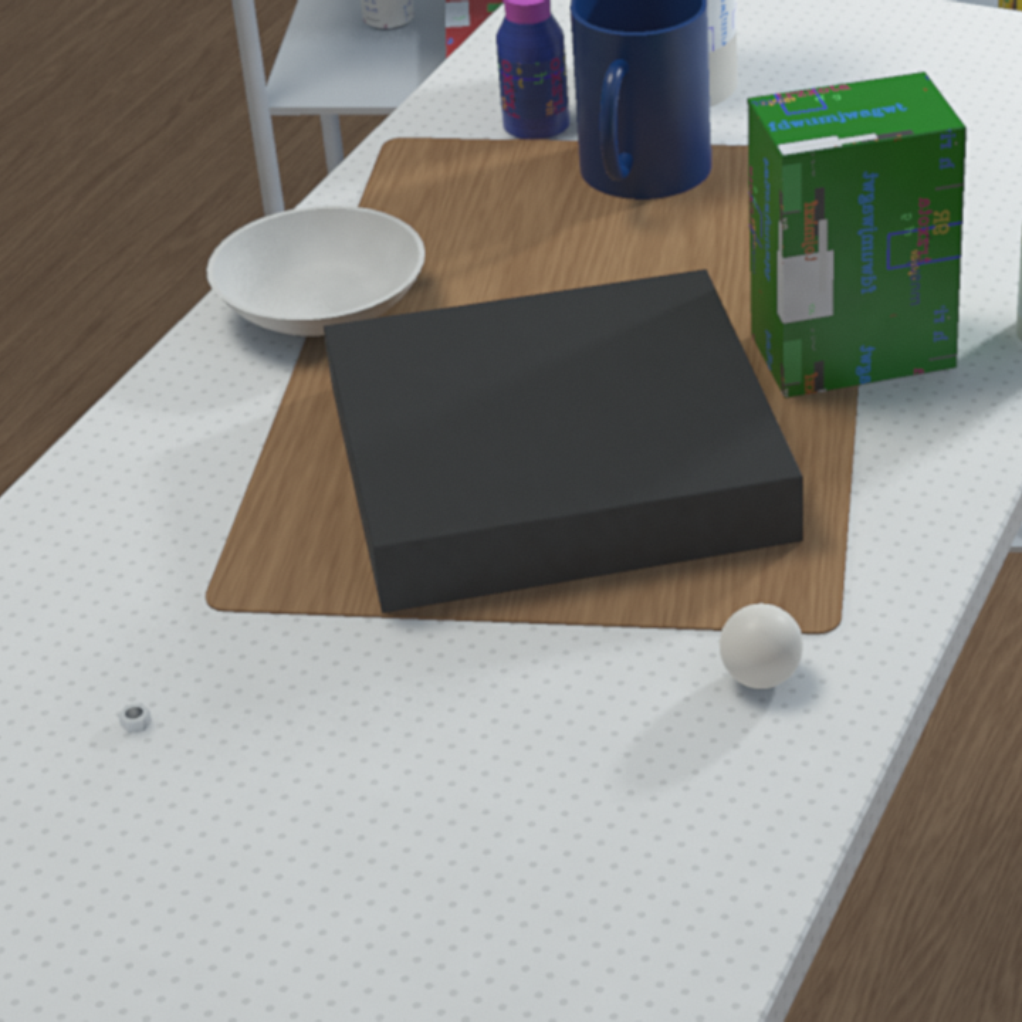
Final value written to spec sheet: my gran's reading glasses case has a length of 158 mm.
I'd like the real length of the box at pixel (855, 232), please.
165 mm.
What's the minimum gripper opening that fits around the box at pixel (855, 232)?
115 mm.
